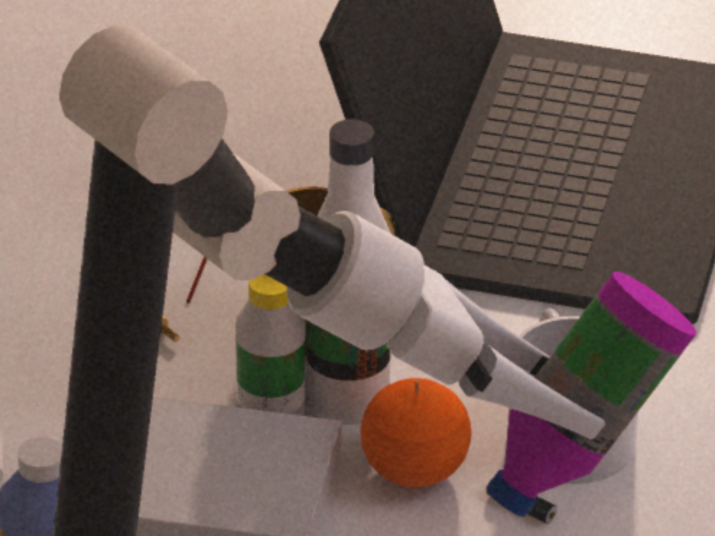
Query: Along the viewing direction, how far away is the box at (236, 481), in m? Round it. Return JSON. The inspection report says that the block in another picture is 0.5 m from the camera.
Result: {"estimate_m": 2.5}
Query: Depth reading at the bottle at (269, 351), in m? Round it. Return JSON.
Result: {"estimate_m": 2.5}
